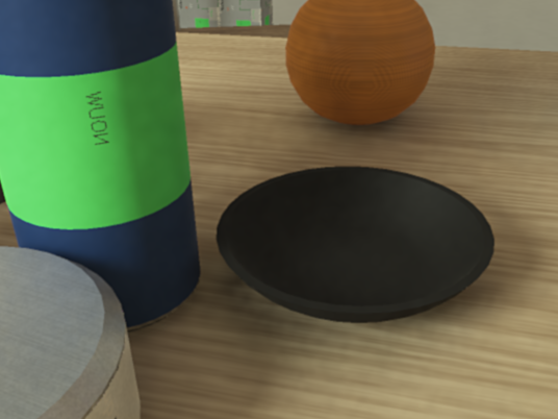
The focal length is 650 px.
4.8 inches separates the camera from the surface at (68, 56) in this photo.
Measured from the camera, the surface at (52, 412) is 4 inches away.
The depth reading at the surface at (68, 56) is 4.8 inches.
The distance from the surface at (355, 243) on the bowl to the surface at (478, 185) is 2.4 inches.
